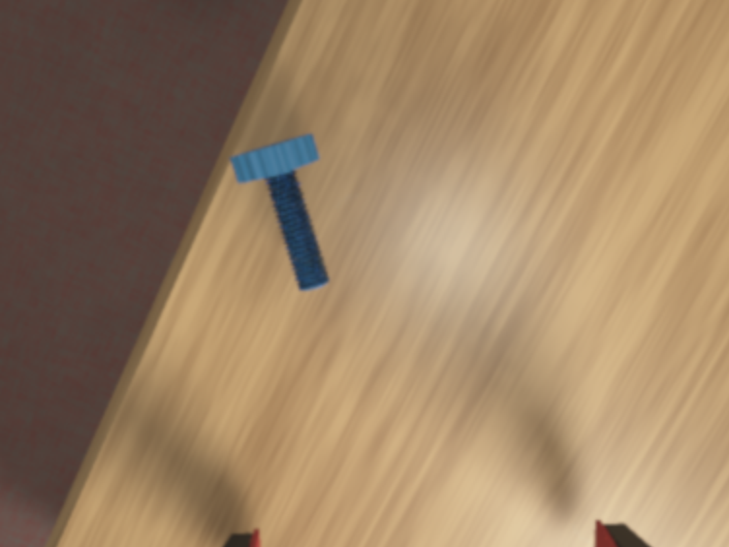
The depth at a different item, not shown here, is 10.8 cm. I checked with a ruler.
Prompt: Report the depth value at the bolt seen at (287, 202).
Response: Along the camera's viewing axis, the bolt seen at (287, 202) is 9 cm out.

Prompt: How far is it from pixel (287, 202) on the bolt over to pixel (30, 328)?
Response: The straight-line distance between pixel (287, 202) on the bolt and pixel (30, 328) is 111.7 cm.

